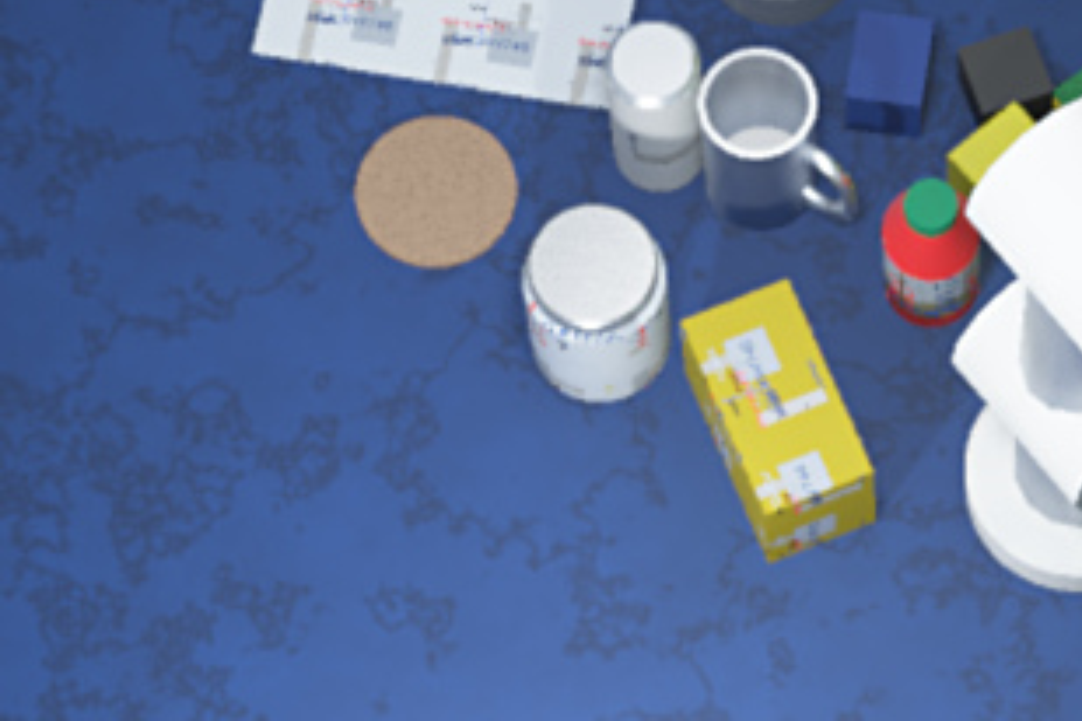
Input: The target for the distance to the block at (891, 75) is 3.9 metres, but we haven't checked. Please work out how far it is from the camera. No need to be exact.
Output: 4.3 metres
